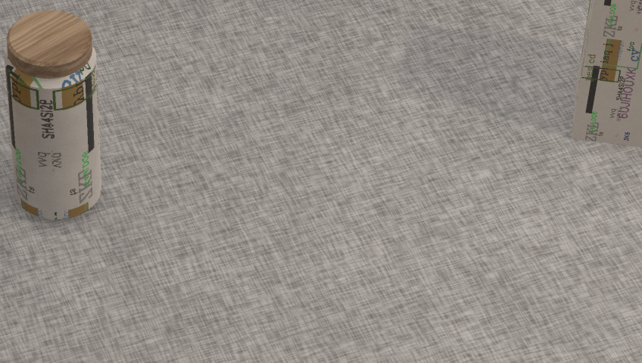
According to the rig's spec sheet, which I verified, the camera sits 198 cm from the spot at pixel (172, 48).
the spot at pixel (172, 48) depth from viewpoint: 198 cm
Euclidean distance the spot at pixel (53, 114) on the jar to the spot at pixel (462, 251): 35 cm
